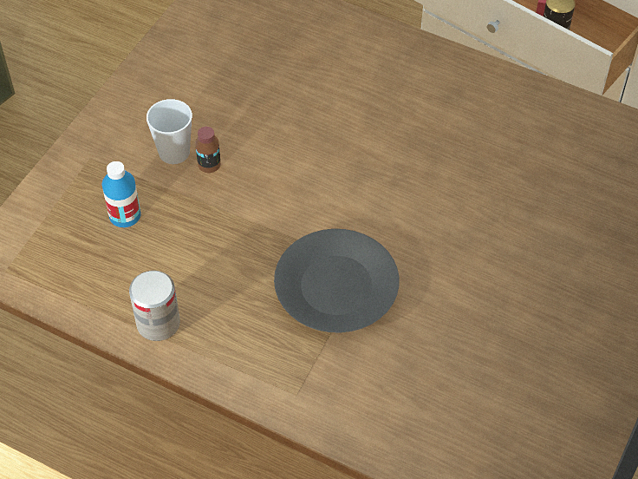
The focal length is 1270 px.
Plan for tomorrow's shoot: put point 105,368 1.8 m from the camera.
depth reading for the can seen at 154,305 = 2 m
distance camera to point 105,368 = 2.8 m
